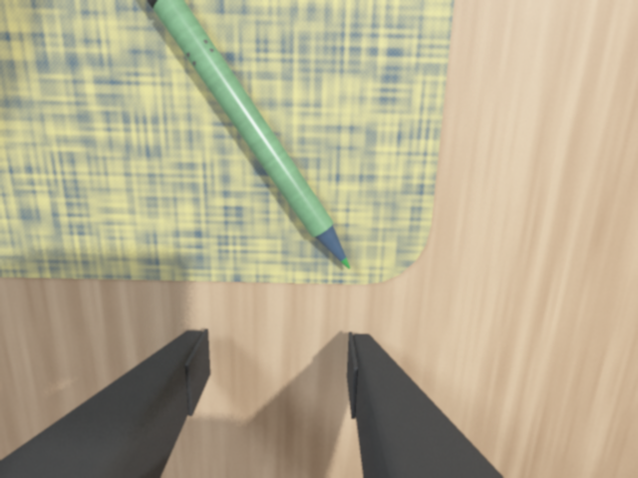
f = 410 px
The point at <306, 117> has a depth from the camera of 10 cm.
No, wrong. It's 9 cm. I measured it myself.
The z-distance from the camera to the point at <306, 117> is 9 cm.
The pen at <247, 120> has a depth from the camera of 8 cm.
